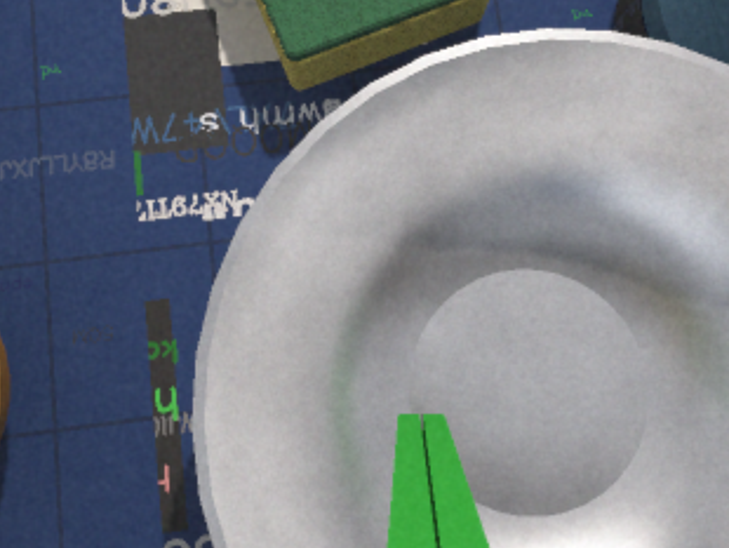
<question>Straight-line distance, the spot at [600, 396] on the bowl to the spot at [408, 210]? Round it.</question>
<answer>9 cm</answer>
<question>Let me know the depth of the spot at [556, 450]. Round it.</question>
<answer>26 cm</answer>
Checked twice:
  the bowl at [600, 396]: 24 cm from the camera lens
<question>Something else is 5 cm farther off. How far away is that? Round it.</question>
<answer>29 cm</answer>
